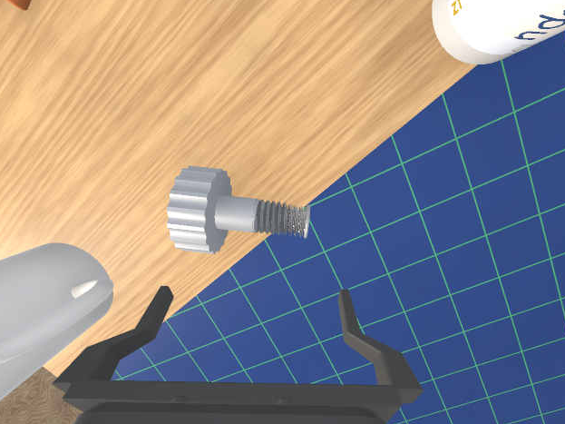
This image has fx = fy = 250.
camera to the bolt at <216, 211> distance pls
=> about 134mm
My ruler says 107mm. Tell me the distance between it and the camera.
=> 107mm
